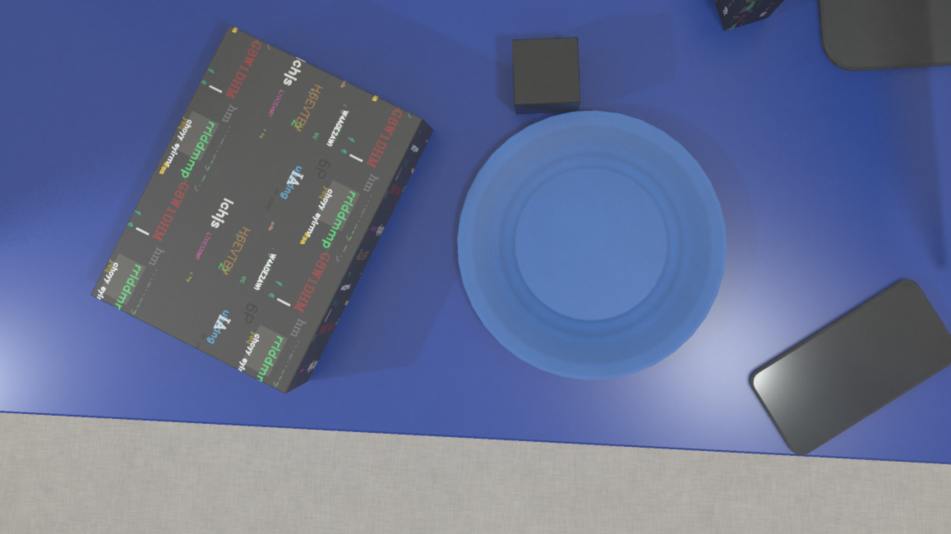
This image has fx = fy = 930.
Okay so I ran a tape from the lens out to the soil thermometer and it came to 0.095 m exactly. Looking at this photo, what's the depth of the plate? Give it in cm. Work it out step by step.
Real size ≈ 21.0 cm
Edge pixels: (458, 245), (726, 245)
Apparent size = 726 - 458 = 268 px
Distance from the camera = focal length · real size / apparent size = 930 · 21.0 / 268 = 72.9 cm
